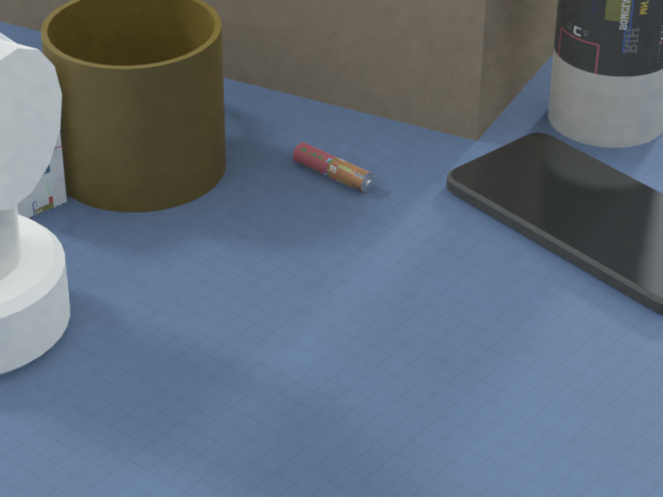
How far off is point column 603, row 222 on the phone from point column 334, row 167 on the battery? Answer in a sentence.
My estimate is 13.2 centimetres.

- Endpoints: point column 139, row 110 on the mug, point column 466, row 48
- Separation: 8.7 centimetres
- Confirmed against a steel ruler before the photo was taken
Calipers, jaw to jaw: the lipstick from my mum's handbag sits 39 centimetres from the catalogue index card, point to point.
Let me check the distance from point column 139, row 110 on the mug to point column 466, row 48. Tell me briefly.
8.7 centimetres, as you mentioned.

